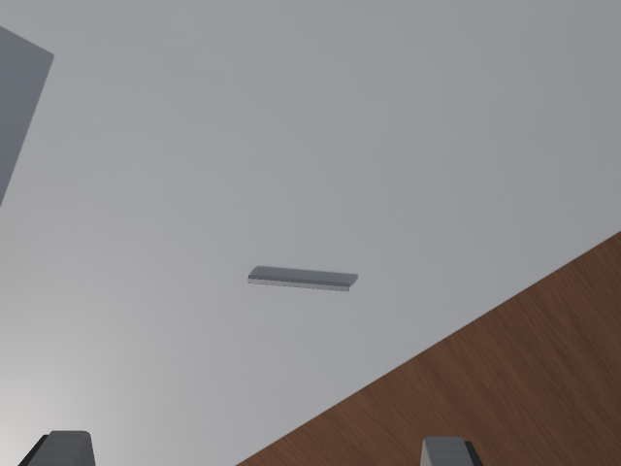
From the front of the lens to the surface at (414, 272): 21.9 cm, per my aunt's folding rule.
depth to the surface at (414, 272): 21.9 cm
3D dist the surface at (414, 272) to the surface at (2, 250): 18.1 cm
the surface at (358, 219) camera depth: 21 cm
